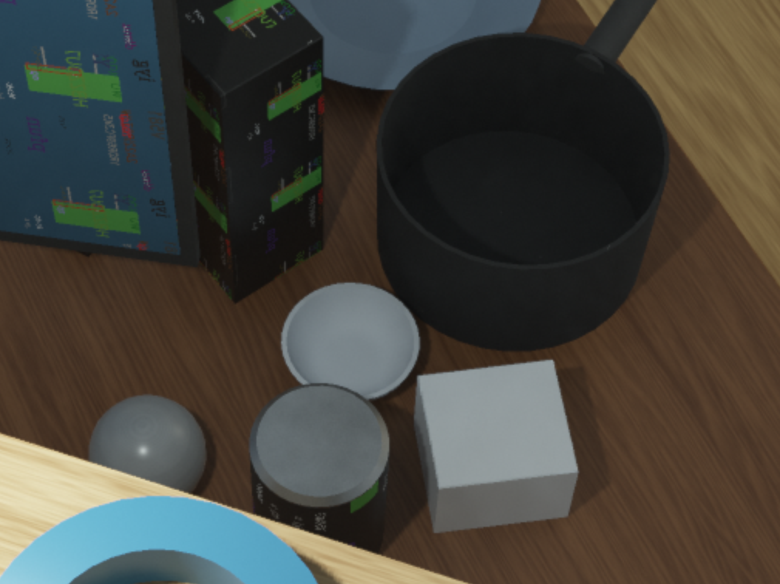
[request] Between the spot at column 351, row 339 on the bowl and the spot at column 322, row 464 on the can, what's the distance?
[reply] 6.9 inches
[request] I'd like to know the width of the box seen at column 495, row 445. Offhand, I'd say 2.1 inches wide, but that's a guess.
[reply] 3.3 inches
